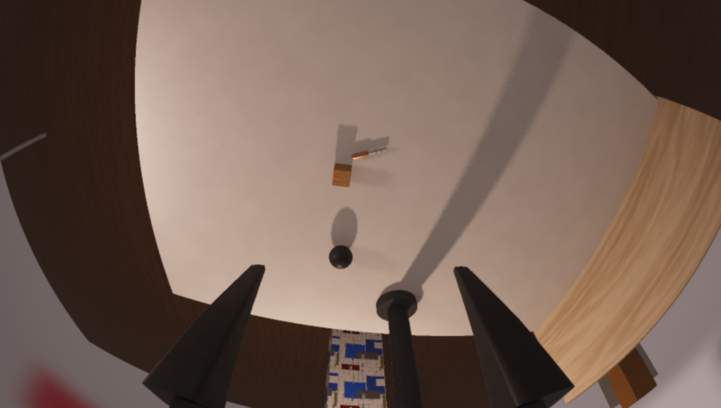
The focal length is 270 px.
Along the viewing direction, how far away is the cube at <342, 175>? Approx. 39.8 centimeters
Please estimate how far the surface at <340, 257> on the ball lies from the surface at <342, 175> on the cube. Approx. 14.4 centimeters
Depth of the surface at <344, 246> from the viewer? Approx. 47.7 centimeters
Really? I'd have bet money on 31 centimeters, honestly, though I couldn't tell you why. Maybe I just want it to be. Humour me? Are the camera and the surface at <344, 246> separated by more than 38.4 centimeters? Yes
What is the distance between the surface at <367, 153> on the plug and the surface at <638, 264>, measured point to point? Approx. 65.2 centimeters
